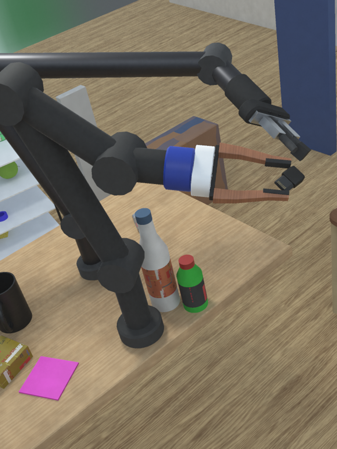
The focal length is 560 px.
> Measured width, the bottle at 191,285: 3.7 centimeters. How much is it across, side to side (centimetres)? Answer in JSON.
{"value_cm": 3.7}
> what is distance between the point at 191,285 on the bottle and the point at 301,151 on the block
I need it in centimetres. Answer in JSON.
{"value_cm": 23.9}
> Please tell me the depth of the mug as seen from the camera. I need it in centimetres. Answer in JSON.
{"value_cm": 84.2}
